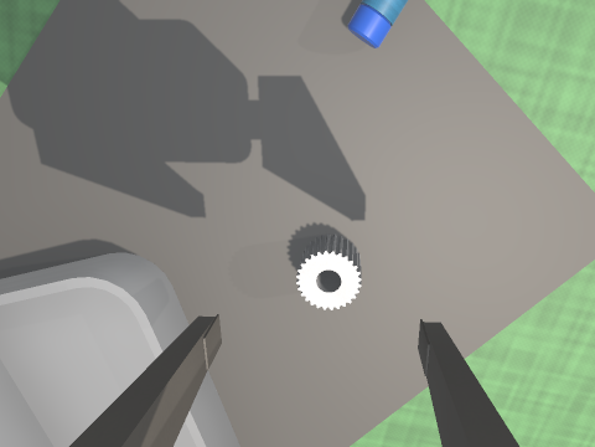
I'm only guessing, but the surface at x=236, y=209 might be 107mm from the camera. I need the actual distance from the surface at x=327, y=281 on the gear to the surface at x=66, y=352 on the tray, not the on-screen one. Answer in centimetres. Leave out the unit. 16.9
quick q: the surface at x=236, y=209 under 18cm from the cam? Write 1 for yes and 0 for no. 0
